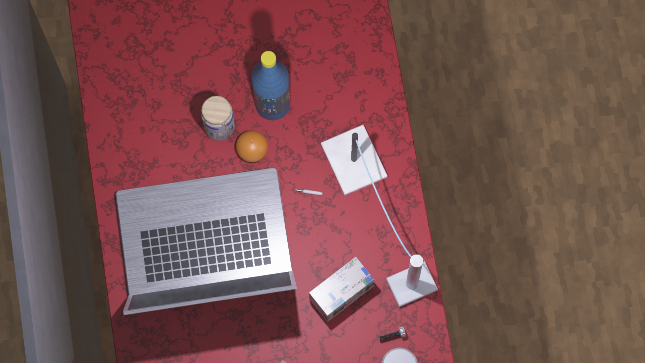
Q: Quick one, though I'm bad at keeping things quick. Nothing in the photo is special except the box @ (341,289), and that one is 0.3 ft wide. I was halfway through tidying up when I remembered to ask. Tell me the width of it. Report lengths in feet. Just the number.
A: 0.3
